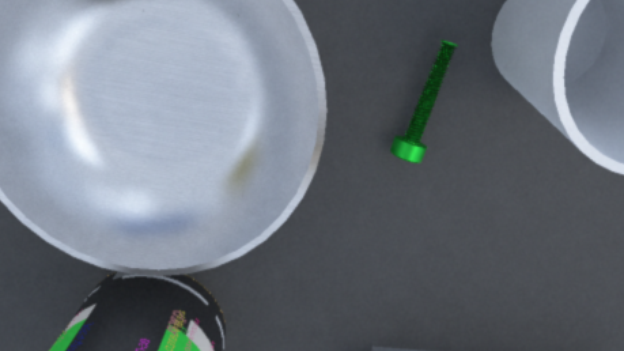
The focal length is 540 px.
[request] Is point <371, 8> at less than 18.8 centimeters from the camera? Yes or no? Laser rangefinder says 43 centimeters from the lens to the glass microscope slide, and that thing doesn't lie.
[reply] No.
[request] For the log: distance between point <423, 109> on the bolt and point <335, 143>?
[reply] Roughly 4.3 centimeters.
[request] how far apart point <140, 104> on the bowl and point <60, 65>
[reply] Roughly 3.5 centimeters.
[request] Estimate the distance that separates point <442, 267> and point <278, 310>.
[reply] Roughly 8.7 centimeters.
